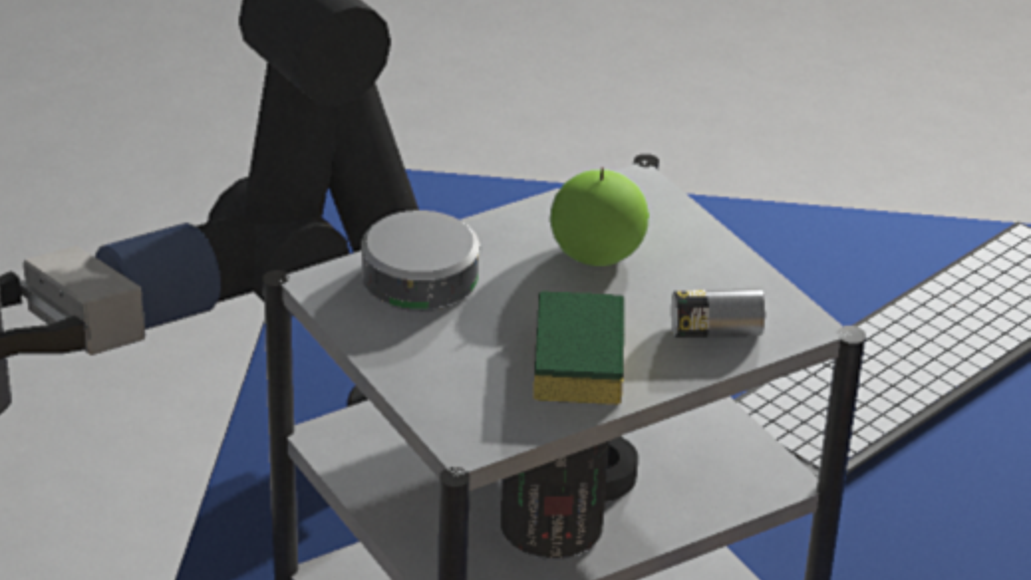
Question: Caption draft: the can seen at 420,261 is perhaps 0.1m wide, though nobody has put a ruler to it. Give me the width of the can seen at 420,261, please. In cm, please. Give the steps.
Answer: Depth ≈ 179.0 cm
Opposite edges: (362, 261), (477, 261)
Size in pixels = 477 - 362 = 115 px
Focal length ≈ 2510 px
Actual size = depth · size in pixels / focal length = 179.0 · 115 / 2510 = 8.2 cm
